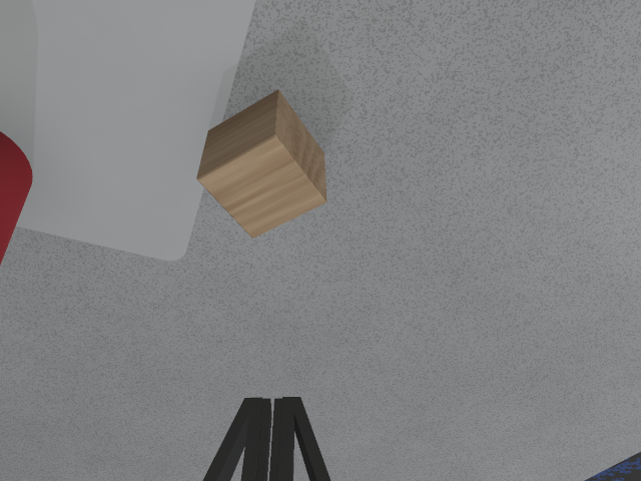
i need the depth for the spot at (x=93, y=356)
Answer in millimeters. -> Depth: 433 mm.
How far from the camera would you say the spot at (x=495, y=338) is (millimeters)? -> That's 429 mm.
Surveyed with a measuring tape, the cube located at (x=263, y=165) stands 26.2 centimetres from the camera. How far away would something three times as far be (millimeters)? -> Going by the figure you gave, it's 786 mm.
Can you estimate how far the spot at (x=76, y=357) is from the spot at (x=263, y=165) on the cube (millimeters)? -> I get 270 mm.
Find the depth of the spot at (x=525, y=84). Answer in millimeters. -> 288 mm.
